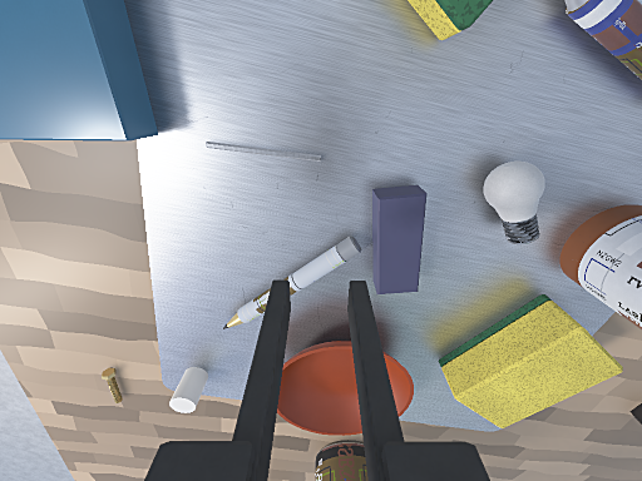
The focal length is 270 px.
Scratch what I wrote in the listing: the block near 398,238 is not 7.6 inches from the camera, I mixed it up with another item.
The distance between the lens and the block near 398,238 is 6.2 inches.
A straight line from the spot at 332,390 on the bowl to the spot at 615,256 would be 8.8 inches long.
